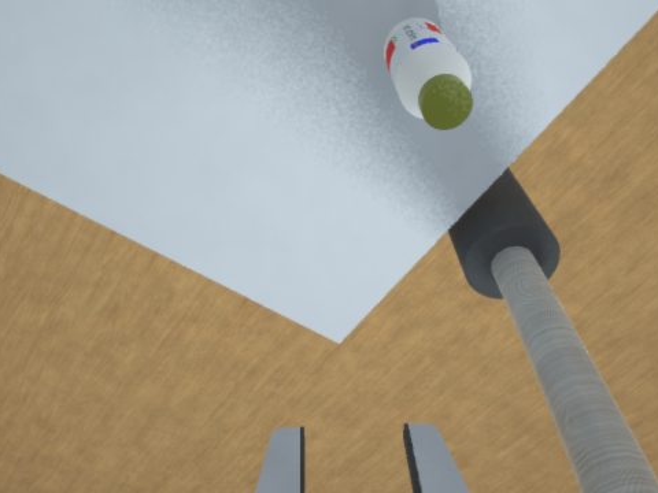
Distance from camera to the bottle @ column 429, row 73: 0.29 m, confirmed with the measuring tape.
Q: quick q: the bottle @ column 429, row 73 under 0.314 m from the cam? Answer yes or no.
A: Yes
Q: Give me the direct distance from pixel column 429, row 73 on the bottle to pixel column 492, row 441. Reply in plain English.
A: It comes to 1.529 m.
